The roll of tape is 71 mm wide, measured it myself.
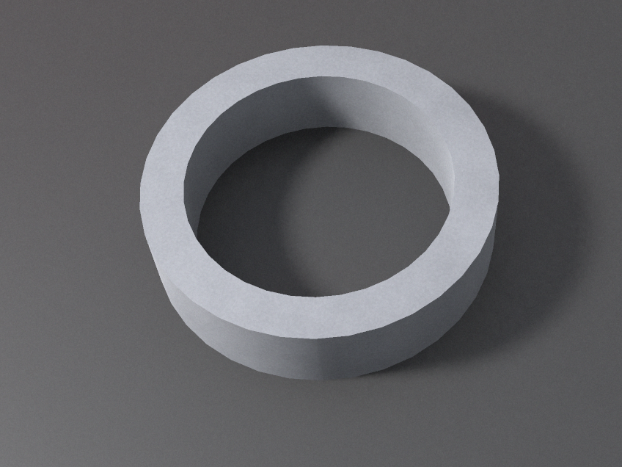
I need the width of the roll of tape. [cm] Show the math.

Physical size ≈ 7.1 cm (from the question)
There's nothing to calculate: the width is 7.1 cm.
